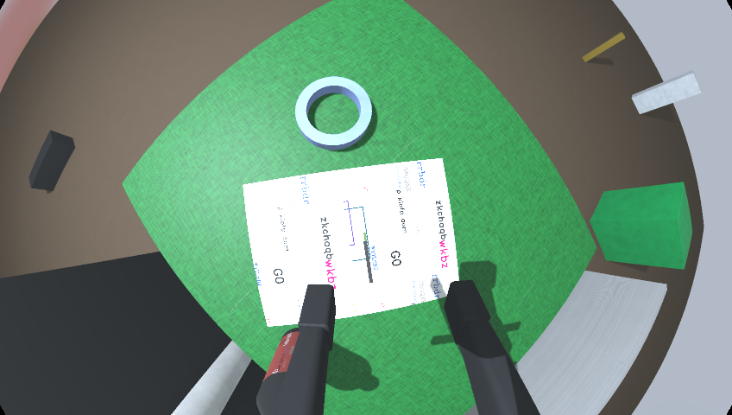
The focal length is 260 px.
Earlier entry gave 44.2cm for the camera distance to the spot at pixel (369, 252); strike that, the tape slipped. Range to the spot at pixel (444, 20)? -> 106.3cm
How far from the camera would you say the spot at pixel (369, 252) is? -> 35.8cm
